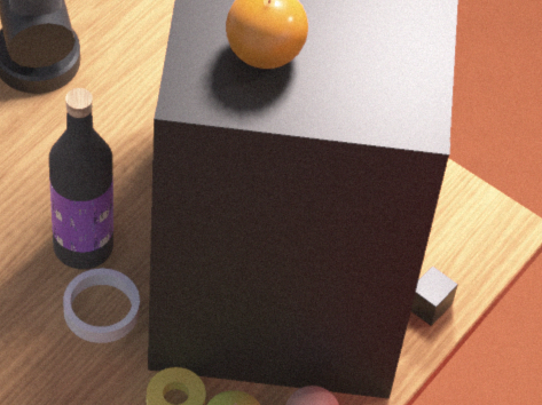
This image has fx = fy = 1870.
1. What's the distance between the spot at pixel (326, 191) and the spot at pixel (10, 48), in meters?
Looks like 0.66 m.
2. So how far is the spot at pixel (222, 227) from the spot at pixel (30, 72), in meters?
That's roughly 0.58 m.
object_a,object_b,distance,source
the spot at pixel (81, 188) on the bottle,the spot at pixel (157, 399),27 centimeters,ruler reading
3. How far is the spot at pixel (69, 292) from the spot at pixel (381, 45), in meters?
0.59 m
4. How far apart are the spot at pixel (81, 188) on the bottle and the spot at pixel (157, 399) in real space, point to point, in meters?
0.27 m, as you mentioned.
